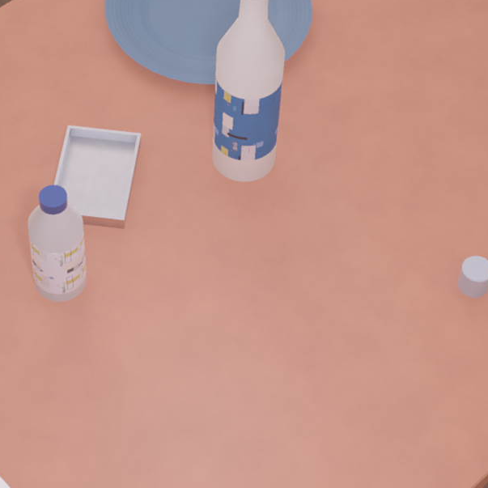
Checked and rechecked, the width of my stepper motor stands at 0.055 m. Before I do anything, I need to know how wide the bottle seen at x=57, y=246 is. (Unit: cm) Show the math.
Depth ≈ 165.9 cm
Opposite edges: (29, 245), (83, 240)
Apparent span = √((83 - 29)² + (245 - 240)²) = 54 px
Focal length ≈ 1550 px
Physical span = depth · apparent span / focal length = 165.9 · 54 / 1550 = 5.8 cm
